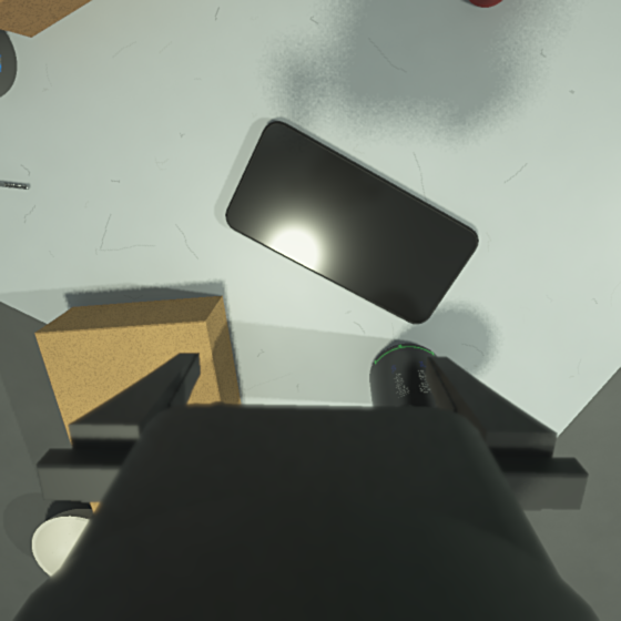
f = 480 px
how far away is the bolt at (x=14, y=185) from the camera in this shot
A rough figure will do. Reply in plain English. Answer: About 31 centimeters from the camera.
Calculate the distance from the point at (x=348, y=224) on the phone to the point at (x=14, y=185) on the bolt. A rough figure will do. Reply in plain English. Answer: ~22 centimeters
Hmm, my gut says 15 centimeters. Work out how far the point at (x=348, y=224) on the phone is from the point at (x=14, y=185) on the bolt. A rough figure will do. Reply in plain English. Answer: Close to 22 centimeters.
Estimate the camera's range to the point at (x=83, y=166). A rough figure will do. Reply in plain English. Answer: 31 centimeters, roughly.
